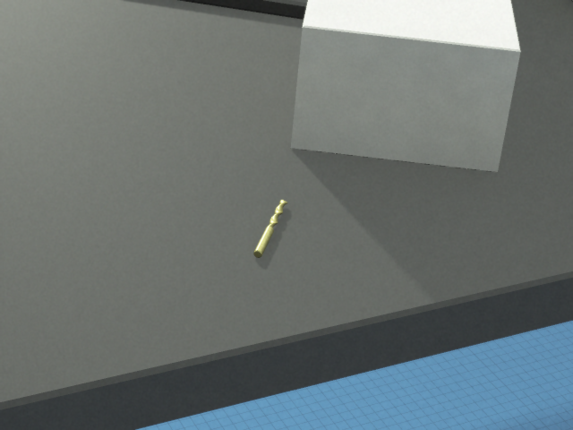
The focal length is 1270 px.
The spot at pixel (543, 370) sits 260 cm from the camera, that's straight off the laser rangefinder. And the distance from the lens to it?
You said it's 260 cm.
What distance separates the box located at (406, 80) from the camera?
Depth: 79.8 cm.
